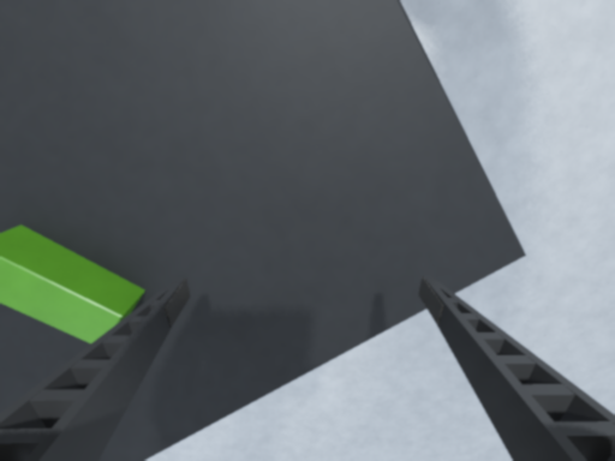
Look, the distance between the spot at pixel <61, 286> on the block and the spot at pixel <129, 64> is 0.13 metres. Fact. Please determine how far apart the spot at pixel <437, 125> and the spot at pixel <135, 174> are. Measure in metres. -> 0.175 metres
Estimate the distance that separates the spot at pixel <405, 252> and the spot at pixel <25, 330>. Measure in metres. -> 0.288 metres
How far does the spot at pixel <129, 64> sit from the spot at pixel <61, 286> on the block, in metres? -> 0.13 metres
